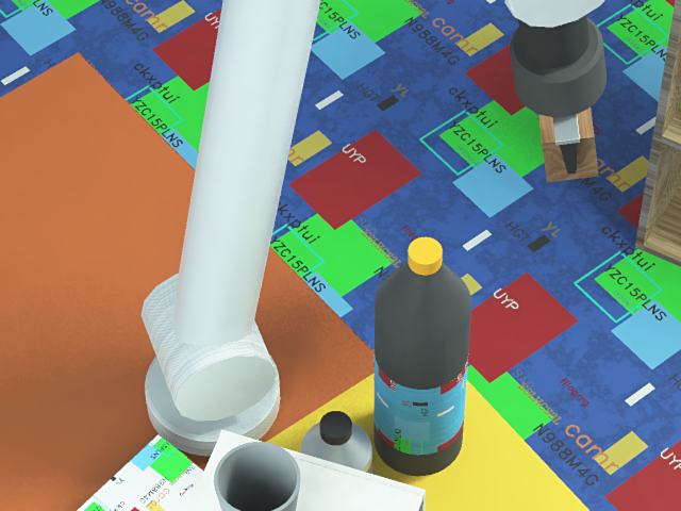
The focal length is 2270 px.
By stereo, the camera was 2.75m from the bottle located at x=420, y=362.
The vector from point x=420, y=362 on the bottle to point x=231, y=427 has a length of 0.33m.
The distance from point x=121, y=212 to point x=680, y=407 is 1.6m.
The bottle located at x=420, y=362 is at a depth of 2.75m.
